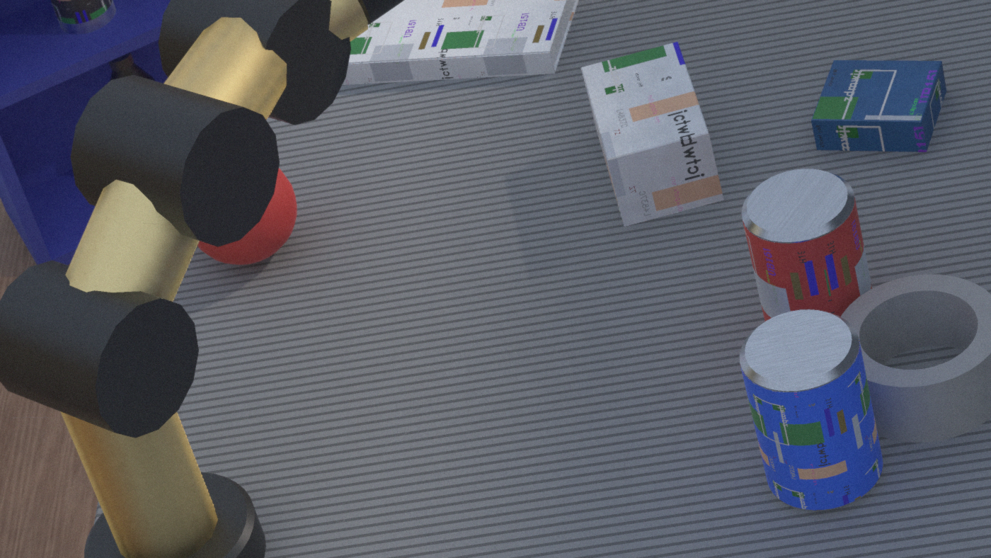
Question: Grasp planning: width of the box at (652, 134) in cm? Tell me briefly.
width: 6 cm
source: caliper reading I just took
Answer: 6 cm wide.

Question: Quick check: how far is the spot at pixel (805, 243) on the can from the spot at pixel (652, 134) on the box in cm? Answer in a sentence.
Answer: It comes to 19 cm.

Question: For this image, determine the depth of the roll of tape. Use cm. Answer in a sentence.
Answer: The camera is 159 cm from the roll of tape.

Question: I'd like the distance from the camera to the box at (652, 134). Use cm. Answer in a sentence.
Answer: It's 171 cm away.

